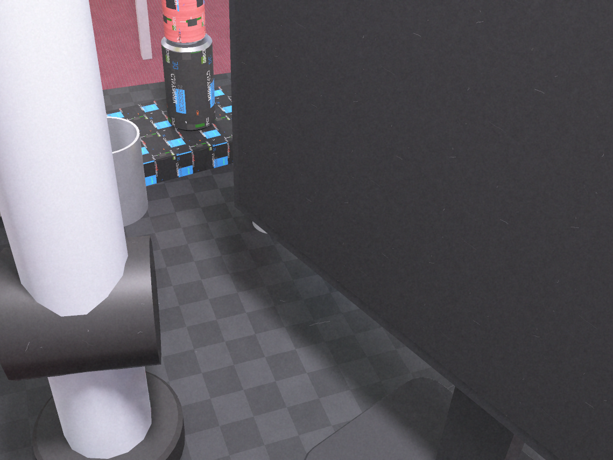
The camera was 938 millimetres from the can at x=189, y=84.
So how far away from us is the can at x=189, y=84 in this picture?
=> 938 millimetres
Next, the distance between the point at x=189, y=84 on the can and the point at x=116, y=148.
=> 129 millimetres
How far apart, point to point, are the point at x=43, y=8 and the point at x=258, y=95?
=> 251 millimetres
